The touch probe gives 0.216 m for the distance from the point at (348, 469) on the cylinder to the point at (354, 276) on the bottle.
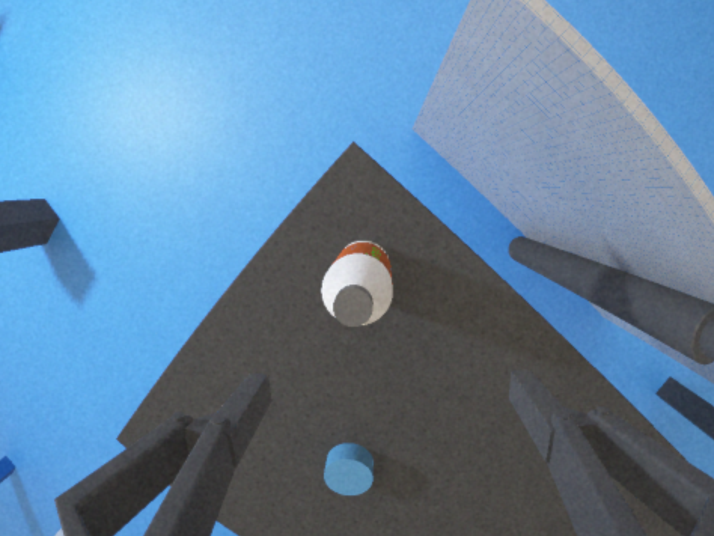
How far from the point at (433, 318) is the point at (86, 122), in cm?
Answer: 122.8 cm
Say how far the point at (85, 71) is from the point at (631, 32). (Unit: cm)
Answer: 165.9 cm
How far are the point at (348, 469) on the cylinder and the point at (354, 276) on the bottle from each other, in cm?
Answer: 21.6 cm
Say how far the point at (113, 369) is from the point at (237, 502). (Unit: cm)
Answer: 101.3 cm
